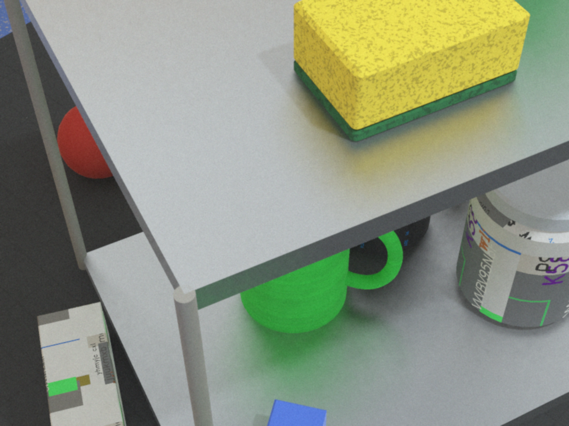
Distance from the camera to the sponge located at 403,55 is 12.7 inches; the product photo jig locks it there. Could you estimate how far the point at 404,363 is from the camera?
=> 21.2 inches.
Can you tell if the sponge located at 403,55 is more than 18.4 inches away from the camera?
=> No.
